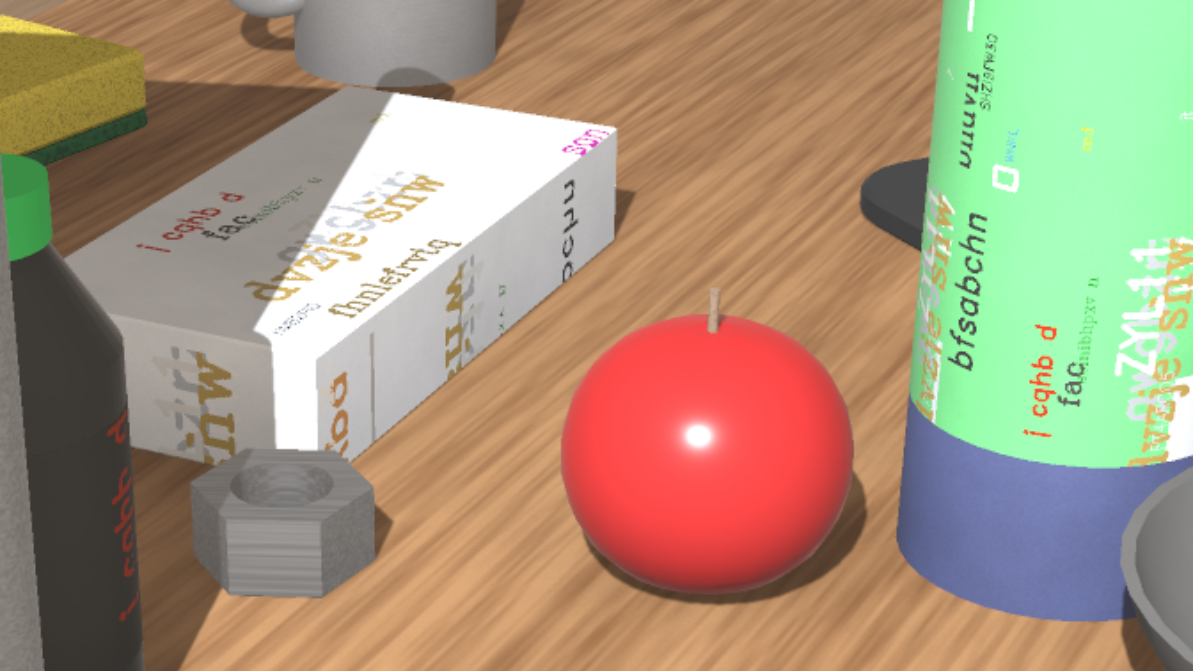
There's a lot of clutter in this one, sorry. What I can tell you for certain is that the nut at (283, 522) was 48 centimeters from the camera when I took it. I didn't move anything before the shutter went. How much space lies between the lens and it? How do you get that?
Distance ~ 48.0 cm (given)
There's nothing to calculate: the depth is 48.0 cm.
